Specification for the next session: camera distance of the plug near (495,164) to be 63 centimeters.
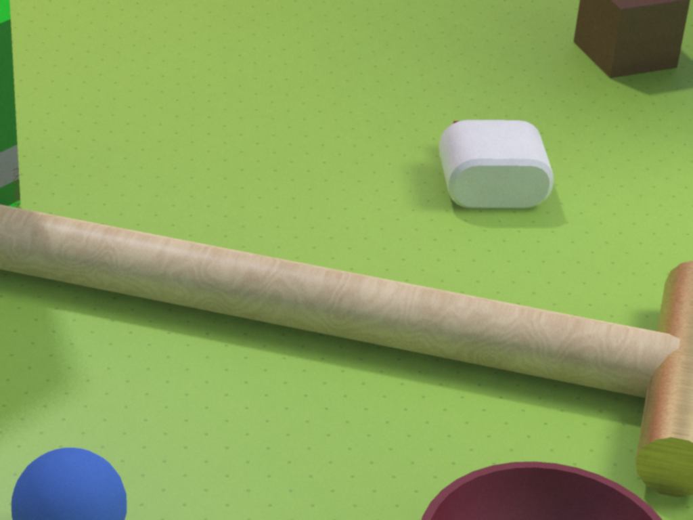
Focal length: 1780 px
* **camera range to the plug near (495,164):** 75 centimeters
